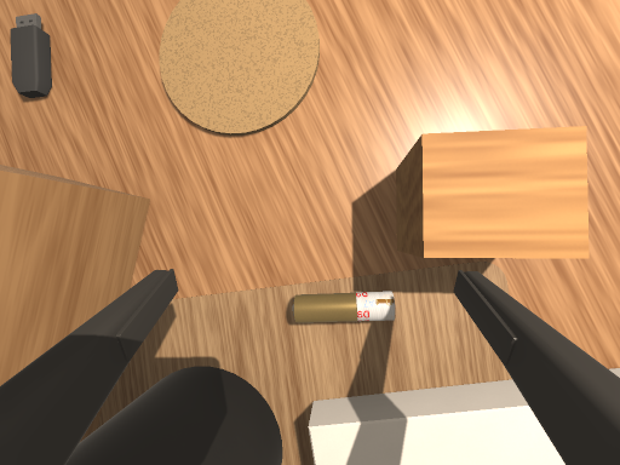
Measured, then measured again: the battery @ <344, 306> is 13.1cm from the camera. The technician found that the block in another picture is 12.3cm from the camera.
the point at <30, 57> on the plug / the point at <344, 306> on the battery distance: 20.5cm
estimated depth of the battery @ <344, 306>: 13.1cm
